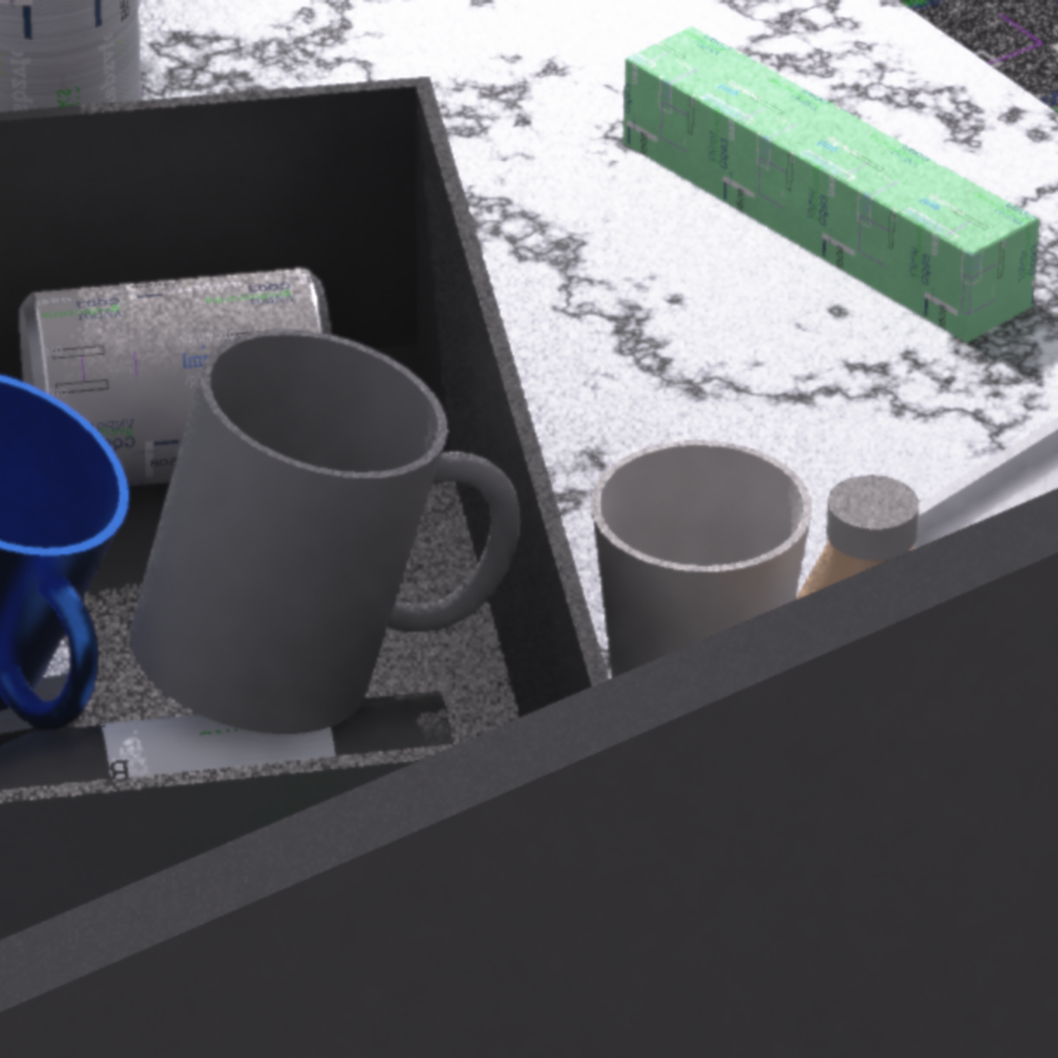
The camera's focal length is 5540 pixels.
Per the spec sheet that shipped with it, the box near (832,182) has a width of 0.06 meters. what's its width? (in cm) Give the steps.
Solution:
Actual span: about 6.0 cm (as stated)
So the width is 6.0 cm.
